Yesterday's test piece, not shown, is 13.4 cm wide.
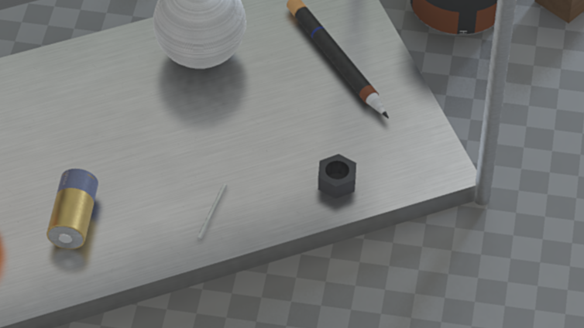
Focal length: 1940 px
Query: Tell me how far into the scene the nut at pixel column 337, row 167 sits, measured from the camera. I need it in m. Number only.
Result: 1.35
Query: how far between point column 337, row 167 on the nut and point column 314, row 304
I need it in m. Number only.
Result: 0.1
